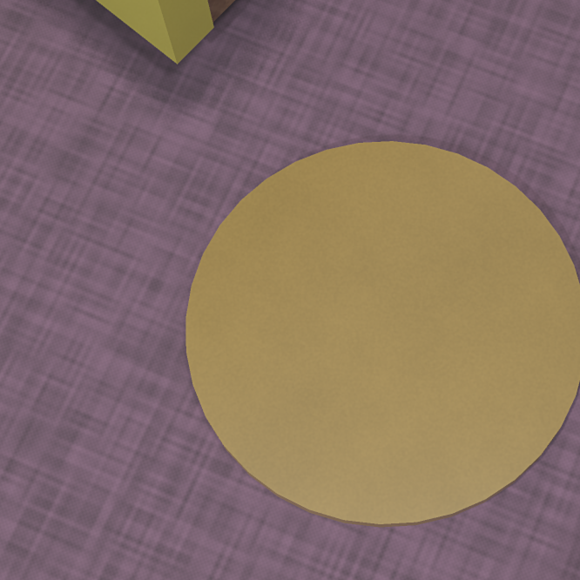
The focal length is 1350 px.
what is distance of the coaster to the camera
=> 28.9 cm
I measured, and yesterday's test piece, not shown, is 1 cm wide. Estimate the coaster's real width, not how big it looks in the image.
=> 8.6 cm
